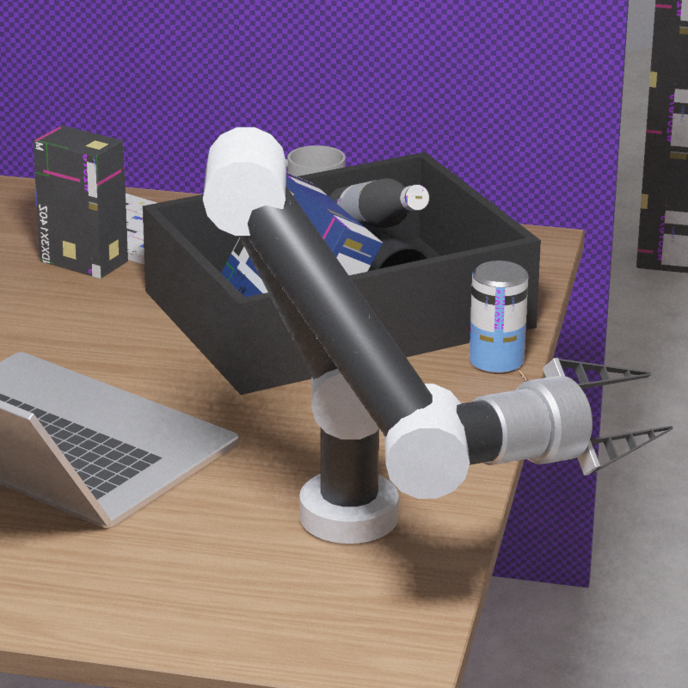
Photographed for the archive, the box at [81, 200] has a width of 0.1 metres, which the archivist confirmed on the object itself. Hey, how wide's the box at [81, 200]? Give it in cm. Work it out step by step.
Physical size = 10.0 cm (as stated)
Answer: 10.0 cm
